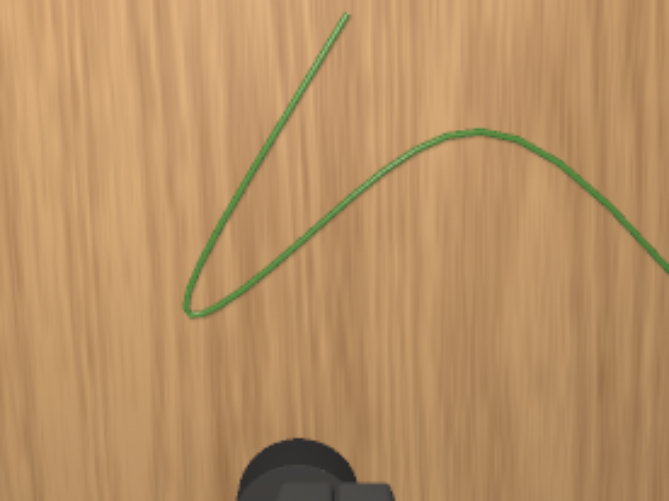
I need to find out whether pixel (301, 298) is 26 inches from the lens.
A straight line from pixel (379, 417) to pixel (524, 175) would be 5 inches long.
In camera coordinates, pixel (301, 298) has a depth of 14 inches.
